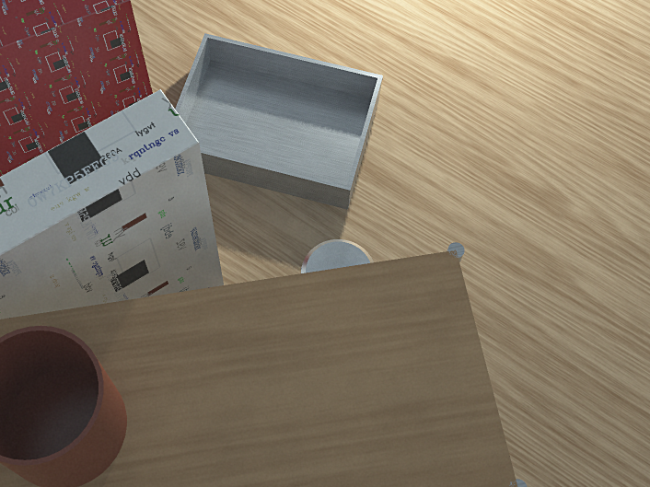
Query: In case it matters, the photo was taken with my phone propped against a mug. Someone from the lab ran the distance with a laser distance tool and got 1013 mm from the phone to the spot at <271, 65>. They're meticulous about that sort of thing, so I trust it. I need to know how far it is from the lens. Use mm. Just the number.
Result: 1013
